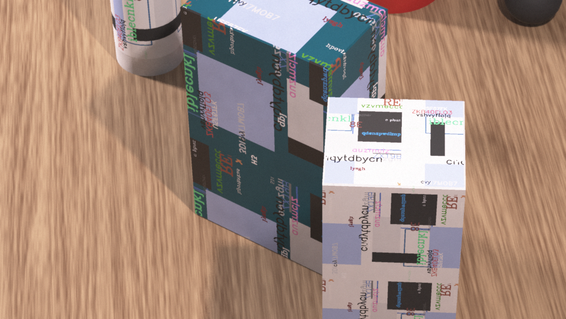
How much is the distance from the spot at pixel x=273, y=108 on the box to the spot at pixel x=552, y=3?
11.3 inches
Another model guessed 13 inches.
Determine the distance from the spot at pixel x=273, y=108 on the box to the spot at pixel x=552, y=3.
11.3 inches
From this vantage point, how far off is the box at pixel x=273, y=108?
38.6 inches
